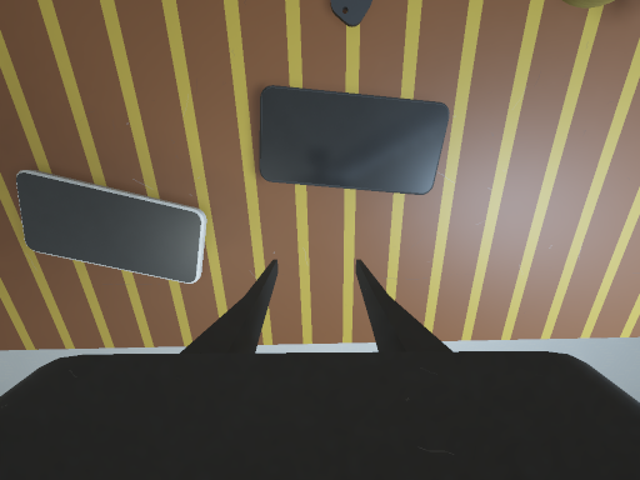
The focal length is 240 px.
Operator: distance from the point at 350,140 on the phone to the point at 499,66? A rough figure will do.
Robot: ~12 centimetres
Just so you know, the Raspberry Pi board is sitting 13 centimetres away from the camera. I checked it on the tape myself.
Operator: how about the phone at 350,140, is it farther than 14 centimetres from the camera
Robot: Yes
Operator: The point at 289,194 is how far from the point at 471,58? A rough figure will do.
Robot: ~17 centimetres
